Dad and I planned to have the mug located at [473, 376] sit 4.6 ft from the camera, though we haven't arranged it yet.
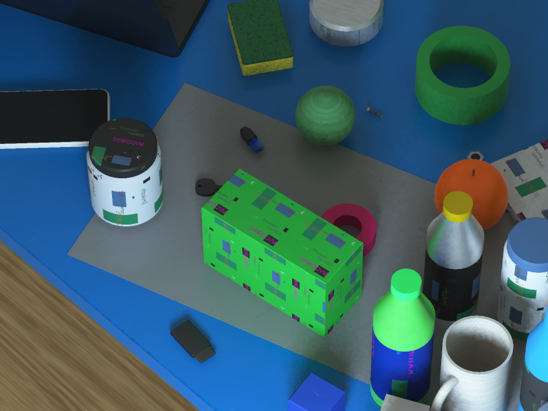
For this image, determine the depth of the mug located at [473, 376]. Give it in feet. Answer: 8.8
